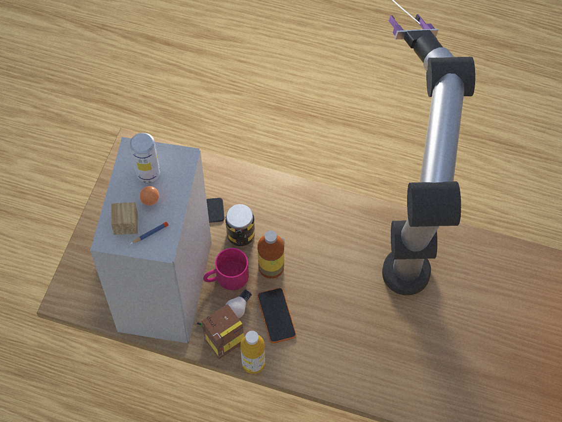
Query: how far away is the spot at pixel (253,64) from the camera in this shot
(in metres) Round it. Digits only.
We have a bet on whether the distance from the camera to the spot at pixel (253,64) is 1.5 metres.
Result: 4.2
